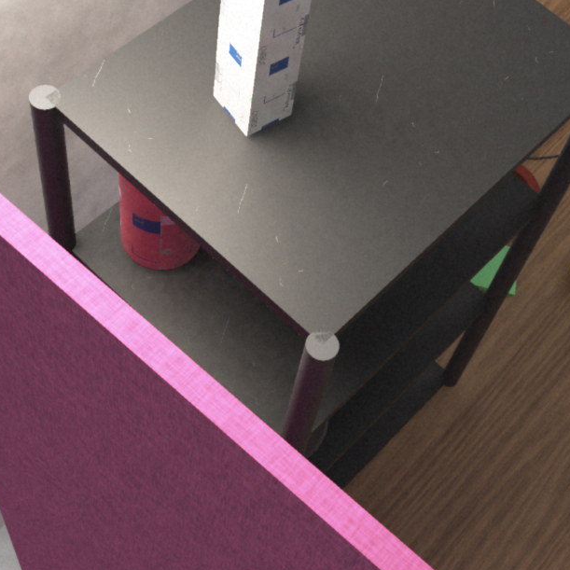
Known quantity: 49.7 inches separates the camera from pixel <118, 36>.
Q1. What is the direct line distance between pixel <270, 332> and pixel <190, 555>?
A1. It comes to 7.6 inches.

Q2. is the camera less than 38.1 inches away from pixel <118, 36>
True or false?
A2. false

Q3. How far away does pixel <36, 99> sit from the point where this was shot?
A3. The depth is 30.6 inches.

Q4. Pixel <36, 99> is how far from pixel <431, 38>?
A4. I get 11.7 inches.

